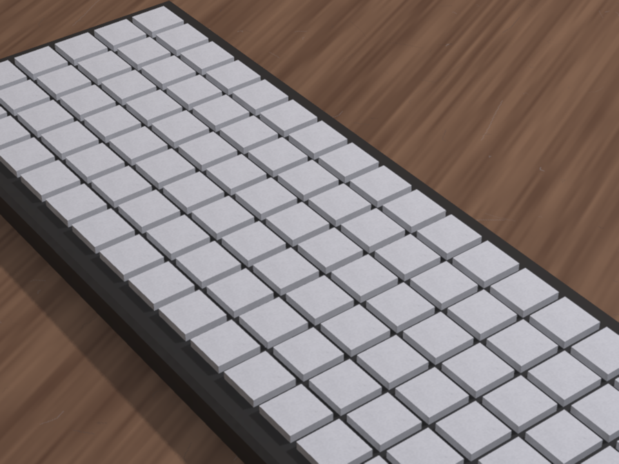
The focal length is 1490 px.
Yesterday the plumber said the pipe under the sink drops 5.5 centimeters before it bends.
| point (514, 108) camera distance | 61.6 centimeters |
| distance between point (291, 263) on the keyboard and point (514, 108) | 15.5 centimeters |
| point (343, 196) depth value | 53.8 centimeters |
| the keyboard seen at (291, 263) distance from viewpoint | 50.7 centimeters |
